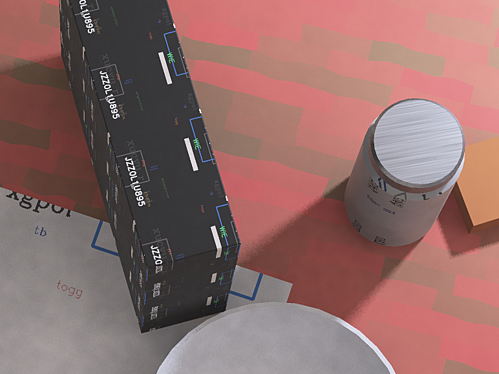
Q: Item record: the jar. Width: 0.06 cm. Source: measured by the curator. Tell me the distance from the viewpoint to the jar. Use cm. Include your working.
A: 0.06 cm can't be right, so I'll go by the picture.
Physical size ≈ 6.2 cm
Edge pixels: (360, 150), (449, 194)
Size in pixels = √((449 − 360)² + (194 − 150)²) = 99 px
Focal length ≈ 2170 px
Distance = focal length × physical size / size in pixels = 2170 × 6.2 / 99 = 135.9 cm
